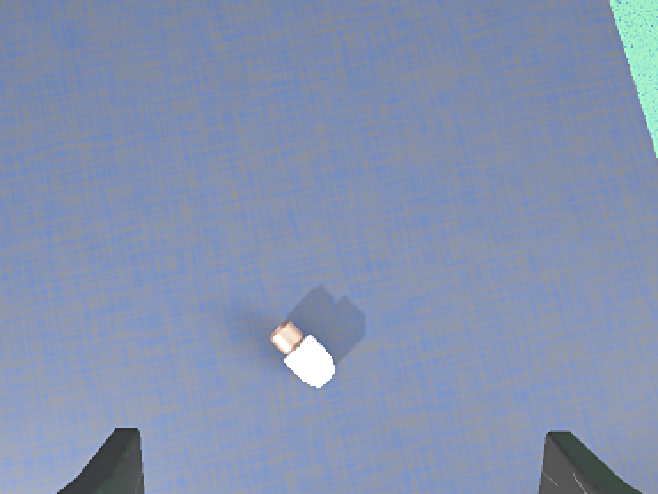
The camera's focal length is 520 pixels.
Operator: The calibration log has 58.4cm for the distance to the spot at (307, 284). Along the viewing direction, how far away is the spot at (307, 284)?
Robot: That's 58.4cm.
